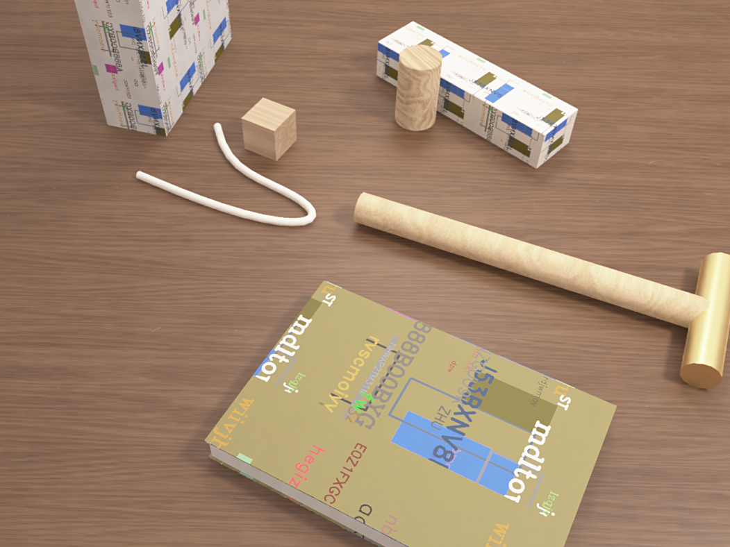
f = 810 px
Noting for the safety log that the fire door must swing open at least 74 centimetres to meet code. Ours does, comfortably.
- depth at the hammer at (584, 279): 59.9 centimetres.
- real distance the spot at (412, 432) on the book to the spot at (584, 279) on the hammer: 18.5 centimetres.
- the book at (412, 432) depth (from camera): 51.2 centimetres.
